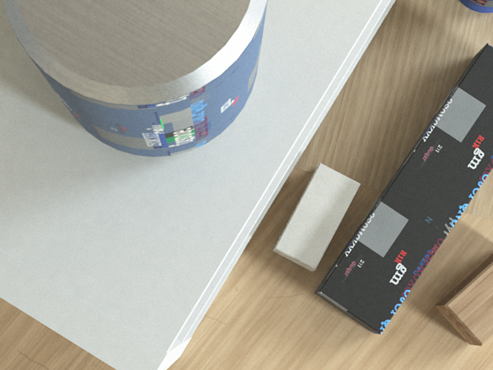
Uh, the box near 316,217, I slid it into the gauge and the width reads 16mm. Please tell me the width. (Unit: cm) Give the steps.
Actual size: about 1.6 cm, as given
There's nothing to calculate: the width is 1.6 cm.
